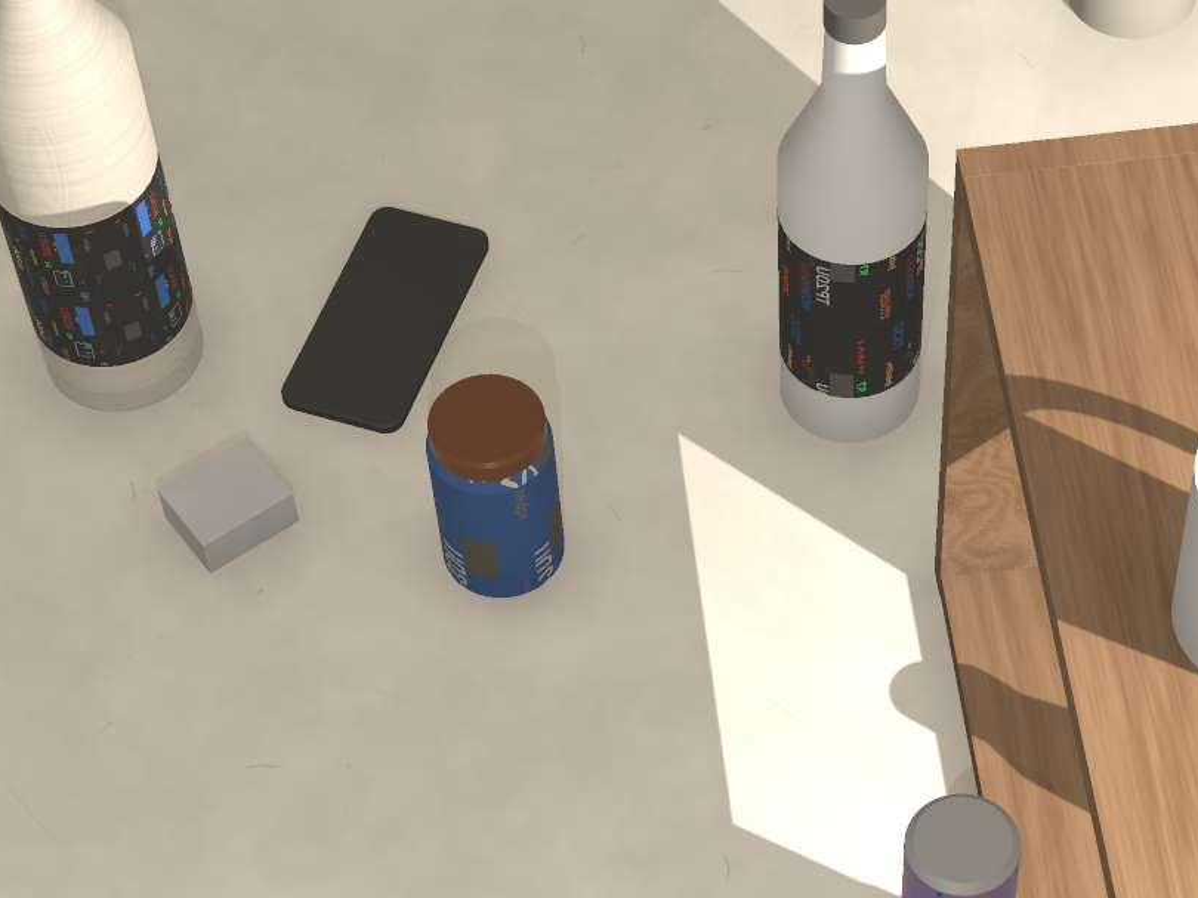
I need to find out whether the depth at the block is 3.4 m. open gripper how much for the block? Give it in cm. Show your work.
Depth ≈ 174.9 cm
Edges: (179, 534), (277, 476)
Size in the image = √((277 - 179)² + (534 - 476)²) = 114 px
Focal length ≈ 3320 px
Real size = depth × size in the image / focal length = 174.9 × 114 / 3320 = 6.0 cm
